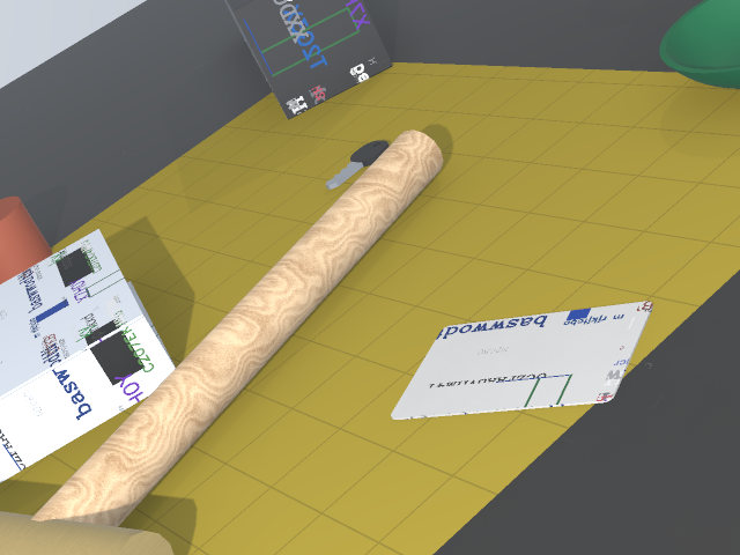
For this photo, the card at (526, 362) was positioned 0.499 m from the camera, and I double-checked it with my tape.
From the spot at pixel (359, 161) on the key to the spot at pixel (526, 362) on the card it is 0.241 m.
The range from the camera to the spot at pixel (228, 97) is 0.913 m.
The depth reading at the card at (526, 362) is 0.499 m.
